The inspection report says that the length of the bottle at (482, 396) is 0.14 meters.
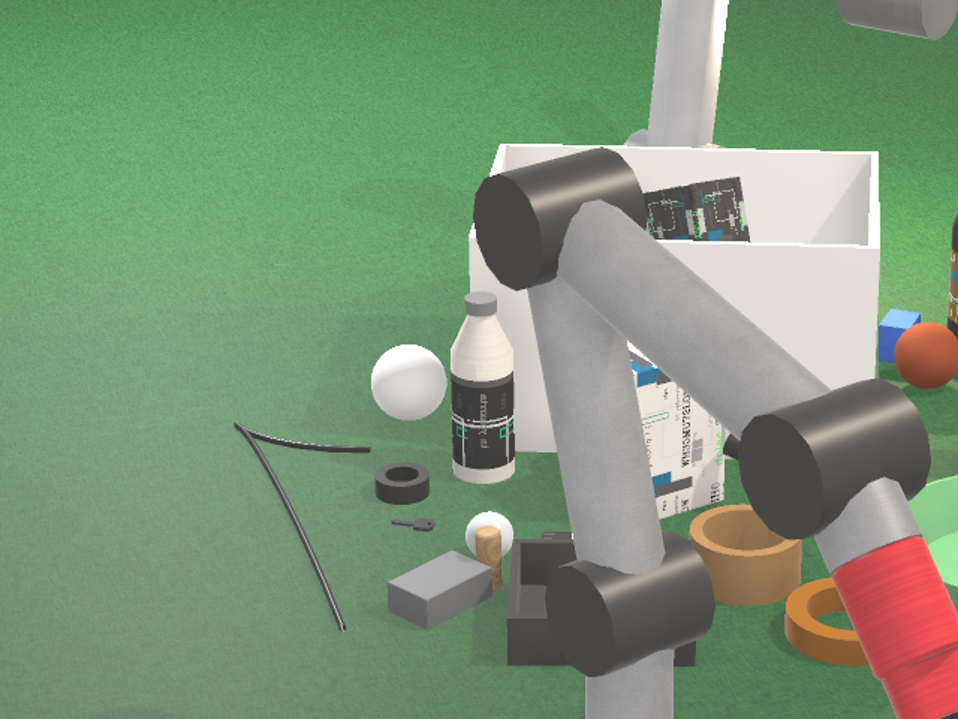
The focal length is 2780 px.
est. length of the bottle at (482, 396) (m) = 0.14
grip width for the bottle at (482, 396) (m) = 0.04
